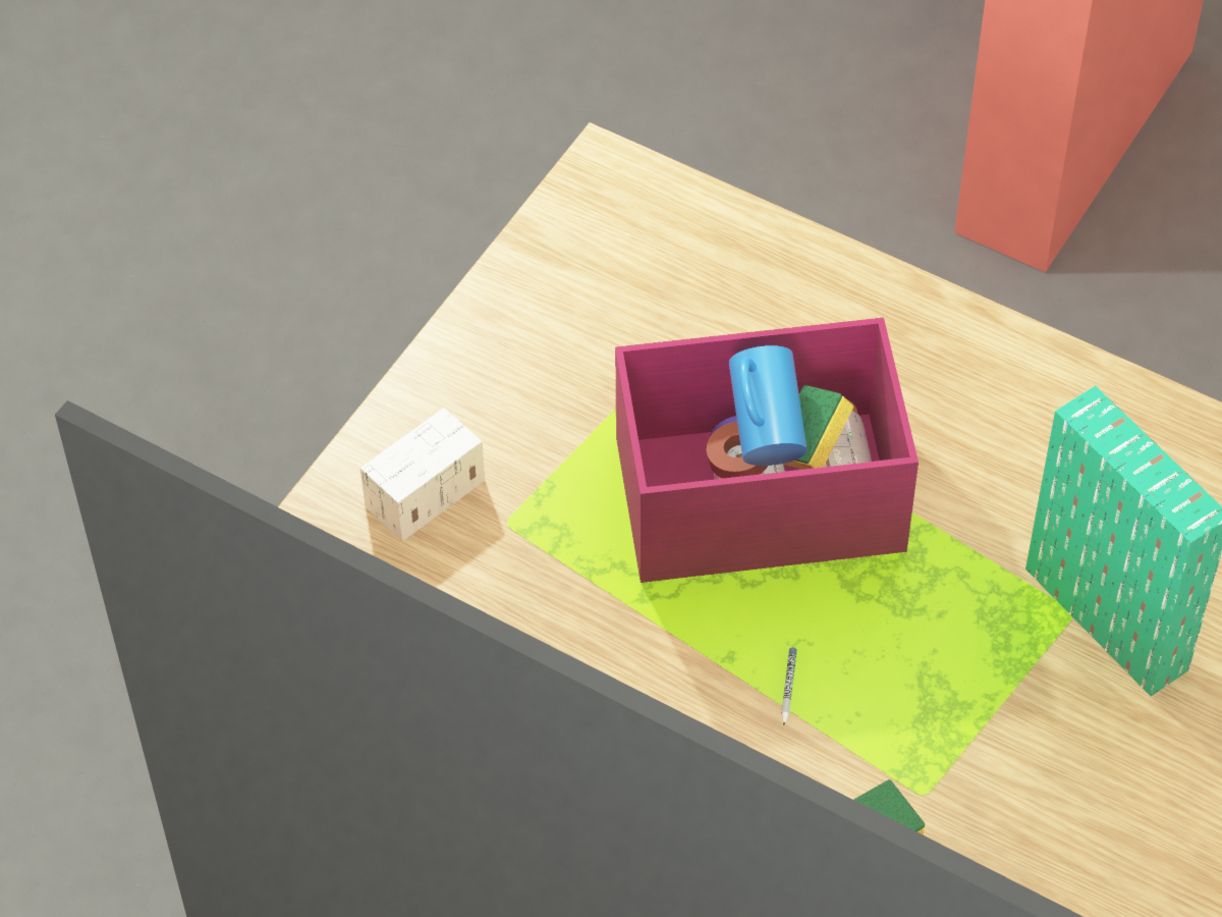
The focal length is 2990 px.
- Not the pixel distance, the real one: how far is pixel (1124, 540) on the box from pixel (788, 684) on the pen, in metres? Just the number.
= 0.4
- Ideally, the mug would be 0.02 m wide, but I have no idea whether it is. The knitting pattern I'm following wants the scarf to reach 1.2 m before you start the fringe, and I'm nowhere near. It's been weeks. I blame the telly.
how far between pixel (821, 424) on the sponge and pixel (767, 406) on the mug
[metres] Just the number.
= 0.08
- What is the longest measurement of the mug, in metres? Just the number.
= 0.13
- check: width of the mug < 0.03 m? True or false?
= False
